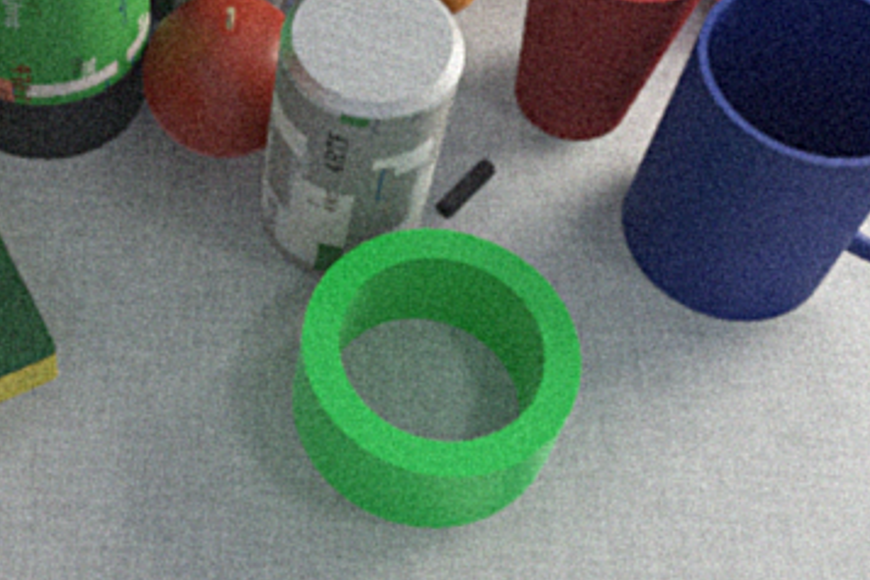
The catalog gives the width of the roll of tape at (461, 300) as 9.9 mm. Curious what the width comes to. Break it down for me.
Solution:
9.9 mm can't be right, so I'll go by the picture.
Depth ≈ 58.4 cm
Opposite edges: (306, 315), (554, 439)
Span in pixels = √((554 - 306)² + (439 - 315)²) = 277 px
Focal length ≈ 1610 px
Actual span = depth × span in pixels / focal length = 58.4 × 277 / 1610 = 10.0 cm
